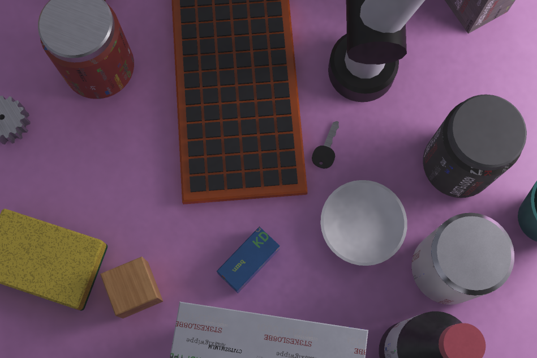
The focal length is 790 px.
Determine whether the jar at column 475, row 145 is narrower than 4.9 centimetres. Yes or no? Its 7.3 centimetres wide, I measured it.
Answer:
no
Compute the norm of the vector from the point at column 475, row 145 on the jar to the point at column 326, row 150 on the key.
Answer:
17.7 centimetres
